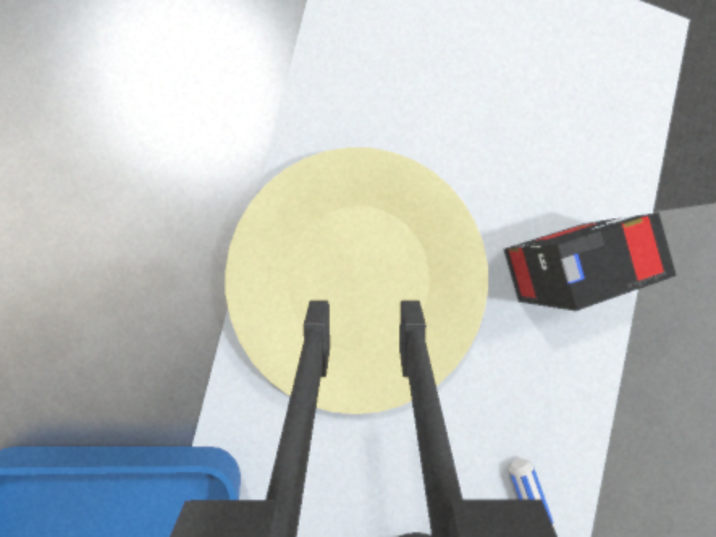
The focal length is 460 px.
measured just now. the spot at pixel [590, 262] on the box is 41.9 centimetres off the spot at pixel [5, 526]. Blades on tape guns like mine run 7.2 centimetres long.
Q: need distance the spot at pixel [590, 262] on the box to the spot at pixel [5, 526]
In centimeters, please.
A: That's given as 41.9 centimetres.
